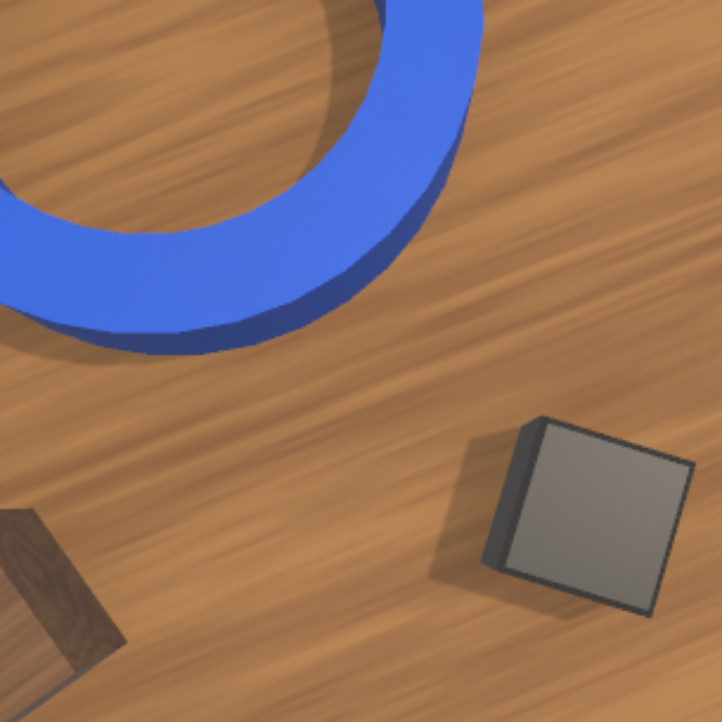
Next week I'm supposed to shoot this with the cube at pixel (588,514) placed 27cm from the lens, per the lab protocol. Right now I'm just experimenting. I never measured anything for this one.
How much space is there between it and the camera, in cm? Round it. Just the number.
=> 15
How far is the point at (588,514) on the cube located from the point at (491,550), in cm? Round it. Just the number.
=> 2
